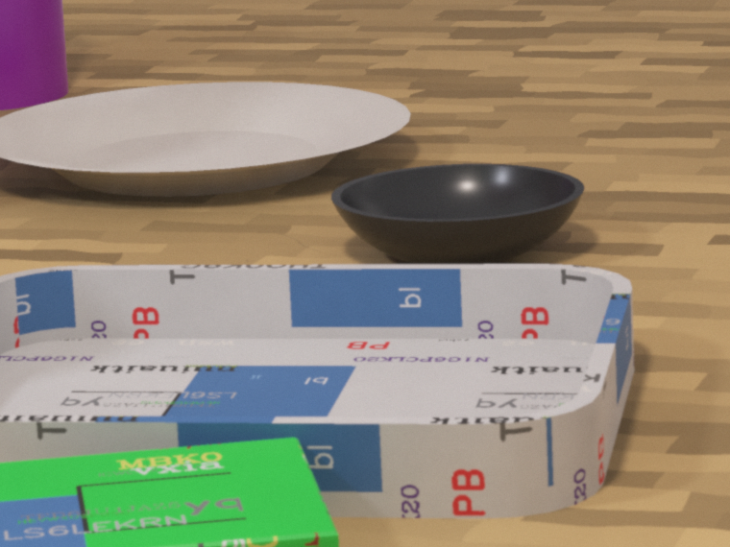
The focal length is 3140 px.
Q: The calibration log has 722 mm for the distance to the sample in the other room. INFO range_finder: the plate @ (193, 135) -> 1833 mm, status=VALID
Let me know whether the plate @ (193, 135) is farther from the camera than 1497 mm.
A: yep
